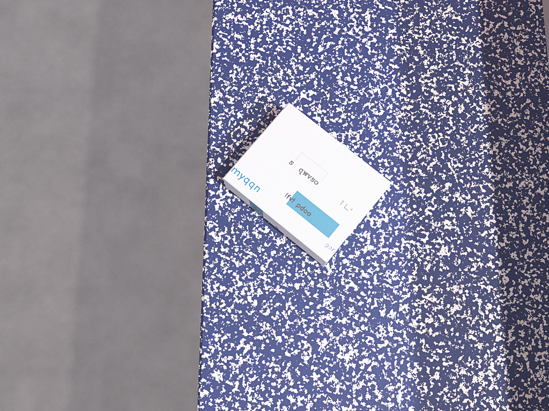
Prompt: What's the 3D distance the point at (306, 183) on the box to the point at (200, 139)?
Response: approx. 76.1cm

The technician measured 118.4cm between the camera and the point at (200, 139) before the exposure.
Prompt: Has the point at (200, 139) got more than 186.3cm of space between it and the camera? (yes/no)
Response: no

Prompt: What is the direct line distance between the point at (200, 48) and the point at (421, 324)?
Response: approx. 87.9cm

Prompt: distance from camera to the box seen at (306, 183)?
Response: approx. 44.5cm

